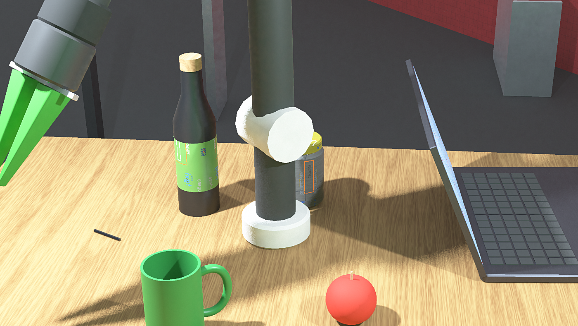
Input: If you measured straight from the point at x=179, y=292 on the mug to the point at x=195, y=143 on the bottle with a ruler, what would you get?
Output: Approximately 318mm
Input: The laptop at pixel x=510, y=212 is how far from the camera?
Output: Approximately 1264mm
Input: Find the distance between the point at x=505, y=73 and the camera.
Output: Approximately 3995mm
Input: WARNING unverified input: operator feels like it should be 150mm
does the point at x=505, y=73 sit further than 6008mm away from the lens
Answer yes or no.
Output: No
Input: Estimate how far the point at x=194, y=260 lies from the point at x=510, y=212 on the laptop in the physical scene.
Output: Approximately 490mm
